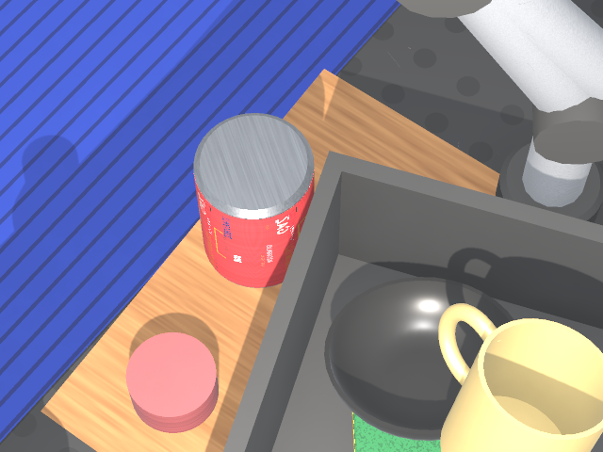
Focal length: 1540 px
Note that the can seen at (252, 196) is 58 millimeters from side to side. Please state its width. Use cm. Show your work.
Physical span = 5.8 cm (from the question)
No estimate is needed, so the answer is 5.8 cm.
